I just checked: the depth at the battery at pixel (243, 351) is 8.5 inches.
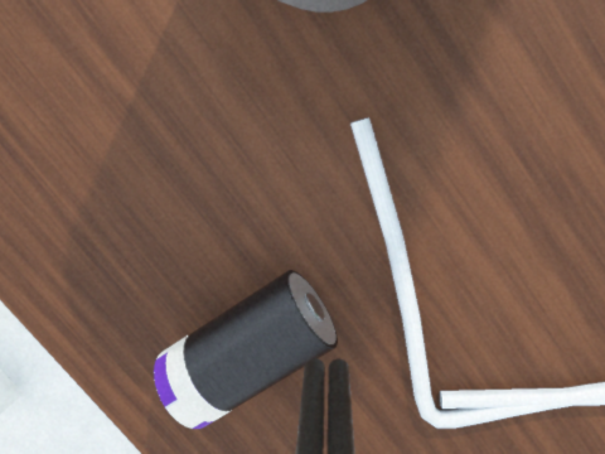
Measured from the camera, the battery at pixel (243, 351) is 8.5 inches away.
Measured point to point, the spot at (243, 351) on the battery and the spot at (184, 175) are 3.6 inches apart.
